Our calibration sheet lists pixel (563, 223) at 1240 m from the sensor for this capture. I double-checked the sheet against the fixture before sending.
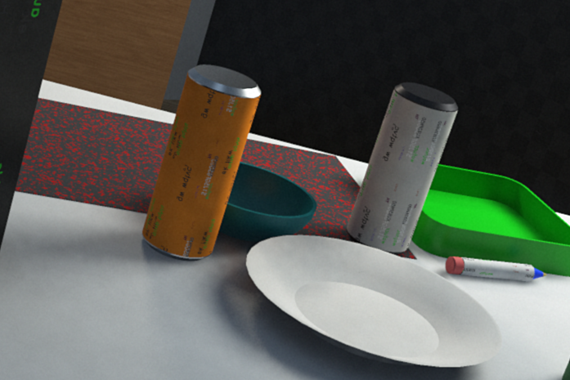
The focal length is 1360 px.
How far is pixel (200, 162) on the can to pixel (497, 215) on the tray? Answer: Around 432 millimeters.
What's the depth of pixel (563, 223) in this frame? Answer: I think there's been a mix-up: it looks like 1240 millimeters, not 1240 m.
